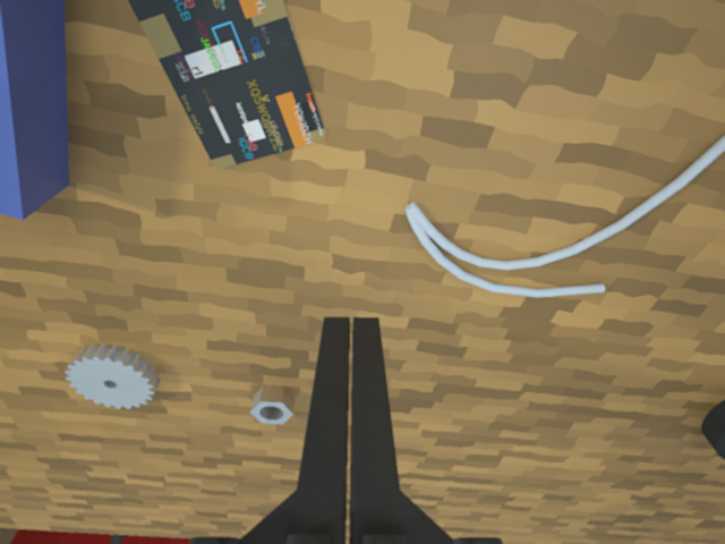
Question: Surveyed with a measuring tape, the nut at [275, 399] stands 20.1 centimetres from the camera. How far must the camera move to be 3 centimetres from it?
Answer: 17.1 centimetres.

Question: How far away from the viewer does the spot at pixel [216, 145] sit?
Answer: About 13.1 centimetres.

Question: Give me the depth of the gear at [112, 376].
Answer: About 19 centimetres.

